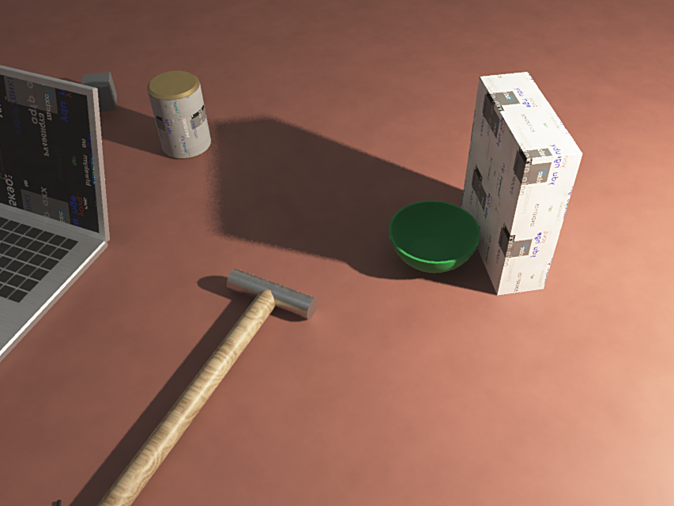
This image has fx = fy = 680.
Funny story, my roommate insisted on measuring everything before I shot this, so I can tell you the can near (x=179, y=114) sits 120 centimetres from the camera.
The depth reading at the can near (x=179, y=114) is 120 centimetres.
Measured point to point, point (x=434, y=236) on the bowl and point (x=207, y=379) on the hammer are 43.7 centimetres apart.
